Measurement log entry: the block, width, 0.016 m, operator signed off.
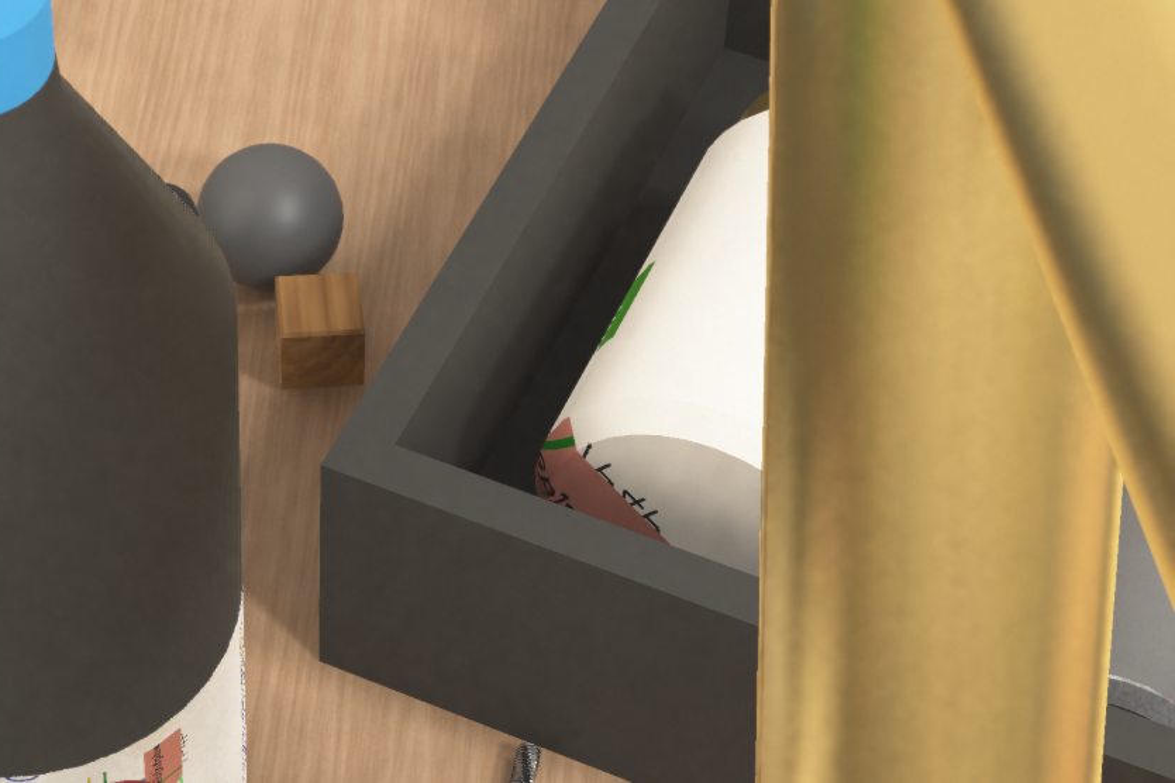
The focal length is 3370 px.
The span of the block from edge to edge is 0.016 m.
